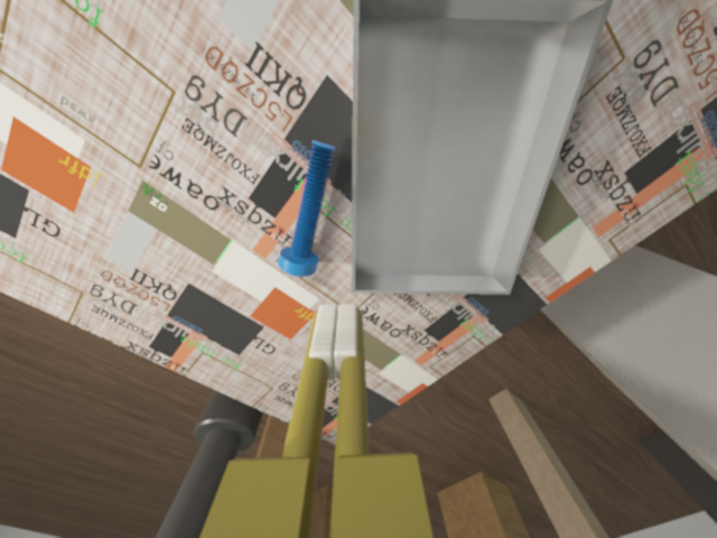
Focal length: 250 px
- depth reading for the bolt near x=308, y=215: 22.2 cm
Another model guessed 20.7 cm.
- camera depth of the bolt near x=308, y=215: 22.2 cm
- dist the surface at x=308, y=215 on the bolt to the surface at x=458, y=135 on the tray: 14.6 cm
